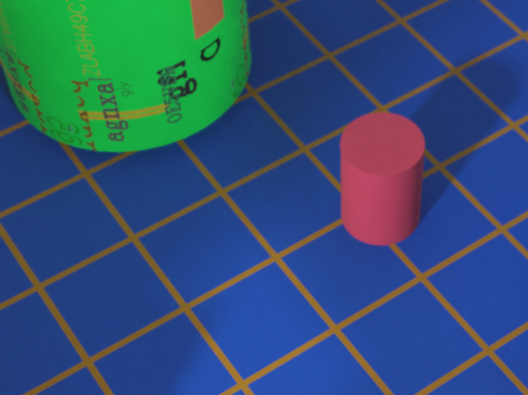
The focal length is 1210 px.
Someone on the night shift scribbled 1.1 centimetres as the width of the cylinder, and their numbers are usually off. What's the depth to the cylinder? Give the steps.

True size ≈ 1.9 cm
Endpoints: (341, 179), (422, 179)
Apparent size = 422 − 341 = 81 px
Depth = focal length × true size ÷ apparent size = 1210 × 1.9 ÷ 81 = 28.4 cm
